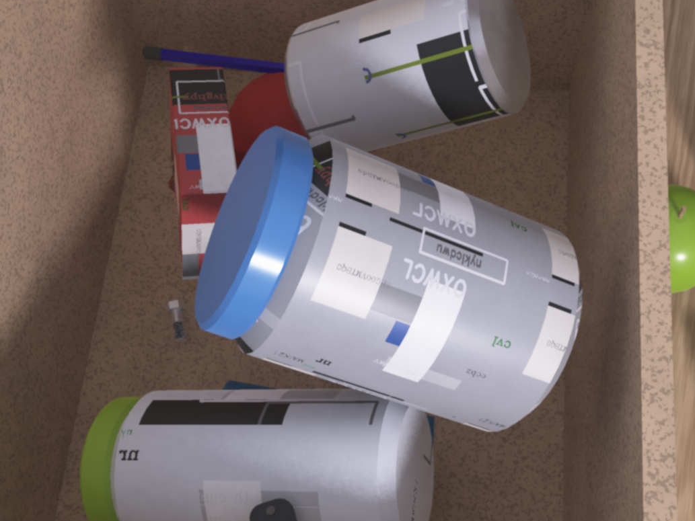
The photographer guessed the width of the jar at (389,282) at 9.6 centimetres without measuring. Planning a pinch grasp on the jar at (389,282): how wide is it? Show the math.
Distance from the camera ≈ 41.0 cm
Endpoints: (352, 387), (435, 181)
Size in the image = √((435 − 352)² + (387 − 181)²) = 222 px
Focal length ≈ 1060 px
Real size = distance from the camera × size in the image / focal length = 41.0 × 222 / 1060 = 8.6 cm
